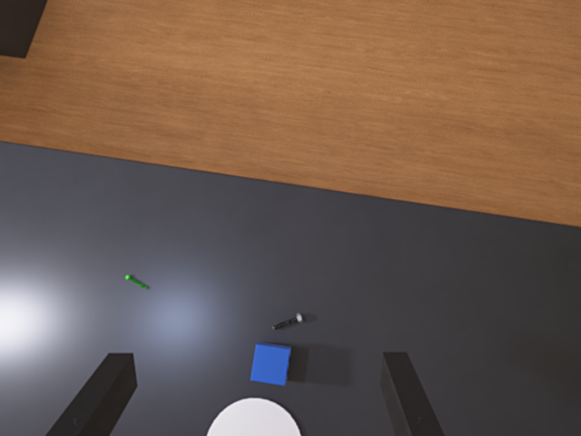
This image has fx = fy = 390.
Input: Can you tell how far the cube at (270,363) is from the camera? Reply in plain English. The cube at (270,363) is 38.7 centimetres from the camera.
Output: That's 38.7 centimetres.
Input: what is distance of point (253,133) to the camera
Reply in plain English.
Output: The camera is 121.5 centimetres from point (253,133).
